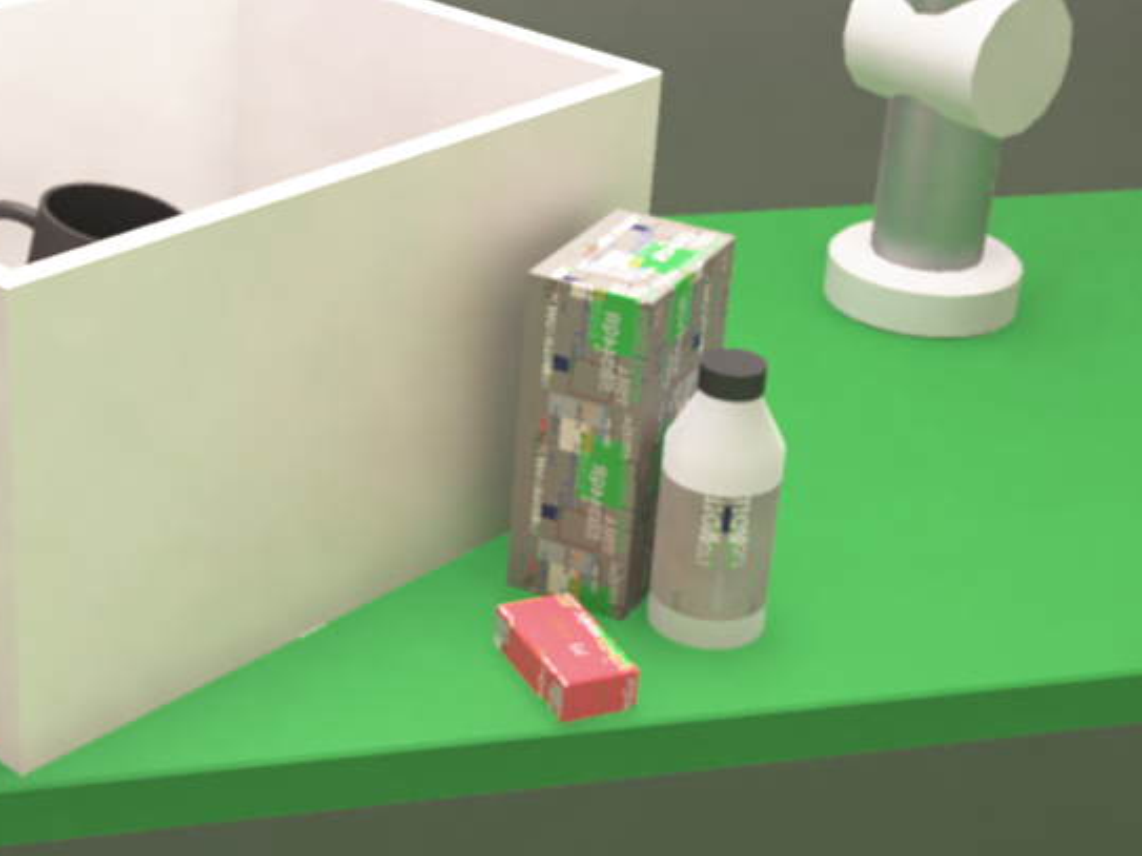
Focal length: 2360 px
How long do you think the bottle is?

About 0.138 meters.

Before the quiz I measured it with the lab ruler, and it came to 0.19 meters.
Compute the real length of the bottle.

0.19 meters.

